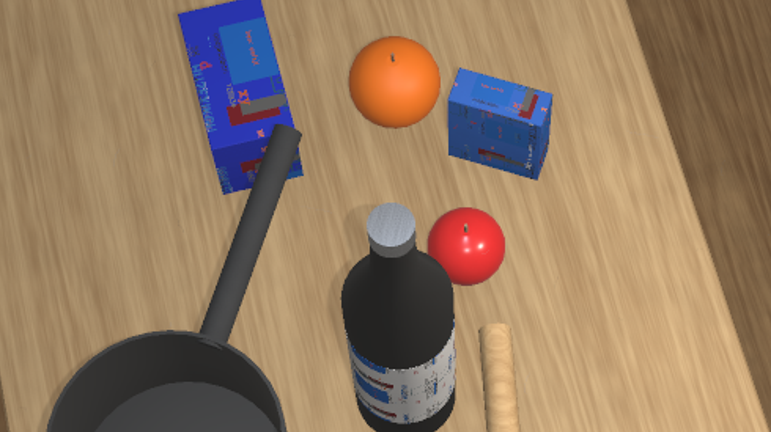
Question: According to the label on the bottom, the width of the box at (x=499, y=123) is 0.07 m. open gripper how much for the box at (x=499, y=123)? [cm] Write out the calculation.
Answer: Actual size = 7.0 cm (given)
There's nothing to calculate: the width is 7.0 cm.
